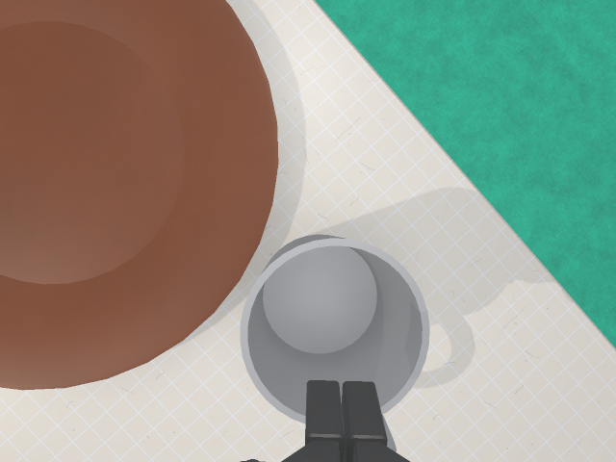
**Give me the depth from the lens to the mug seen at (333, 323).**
22.9 centimetres

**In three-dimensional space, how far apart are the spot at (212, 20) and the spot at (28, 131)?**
12.5 centimetres

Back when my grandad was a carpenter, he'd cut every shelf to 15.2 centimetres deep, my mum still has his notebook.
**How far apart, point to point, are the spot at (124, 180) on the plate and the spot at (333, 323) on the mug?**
15.1 centimetres

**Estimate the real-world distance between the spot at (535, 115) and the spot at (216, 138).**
117.5 centimetres

